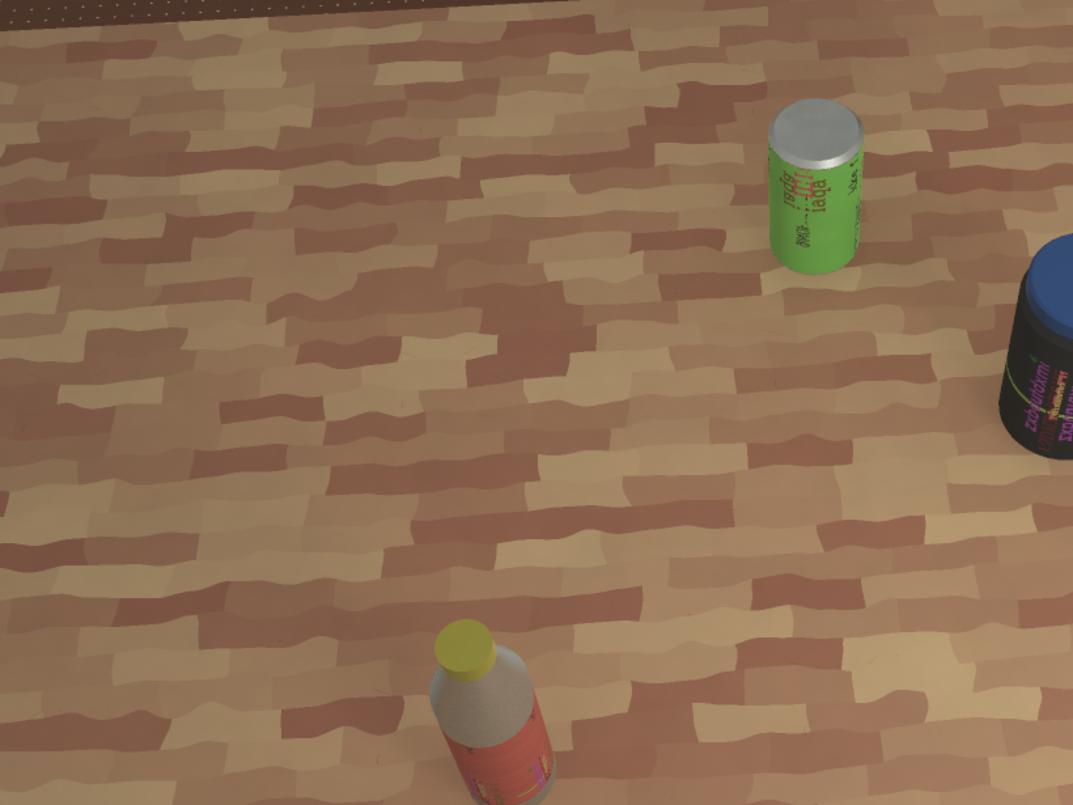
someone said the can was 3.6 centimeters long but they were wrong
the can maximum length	13 centimeters.
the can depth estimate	112.6 centimeters.
